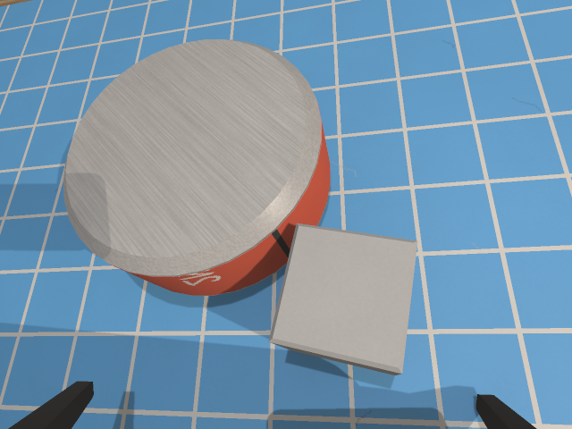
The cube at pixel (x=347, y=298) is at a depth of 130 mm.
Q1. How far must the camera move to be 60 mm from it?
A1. 70 mm.

